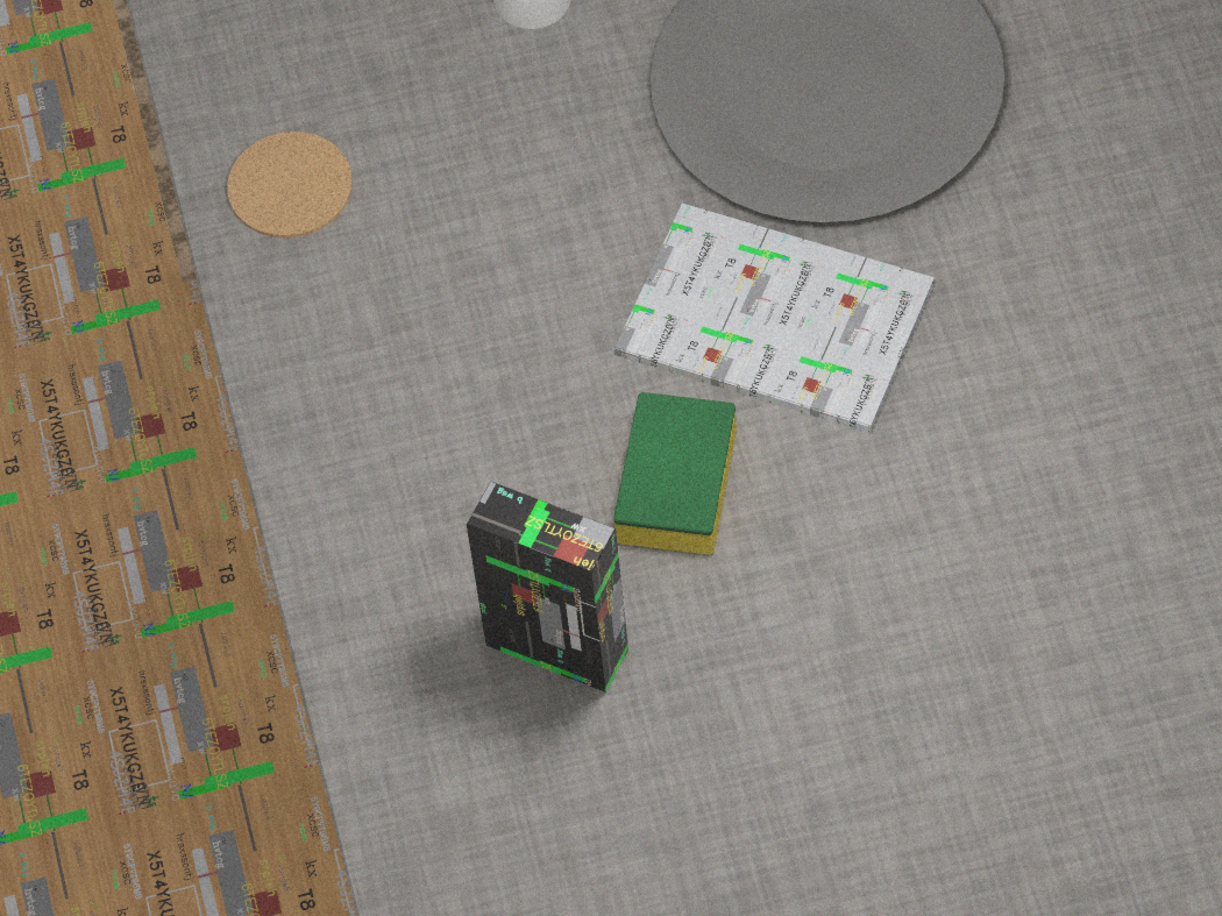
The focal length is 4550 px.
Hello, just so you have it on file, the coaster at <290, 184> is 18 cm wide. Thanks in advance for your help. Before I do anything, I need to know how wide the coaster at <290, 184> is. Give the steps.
Actual size = 18.0 cm (as stated)
Answer: 18.0 cm
